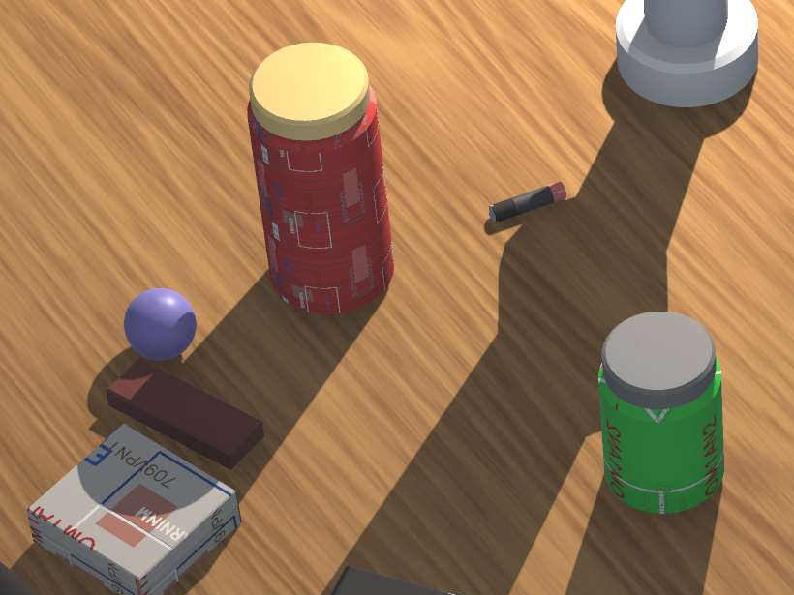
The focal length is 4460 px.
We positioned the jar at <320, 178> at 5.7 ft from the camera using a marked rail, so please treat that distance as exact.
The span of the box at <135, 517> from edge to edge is 0.2 ft.
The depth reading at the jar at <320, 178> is 5.7 ft.
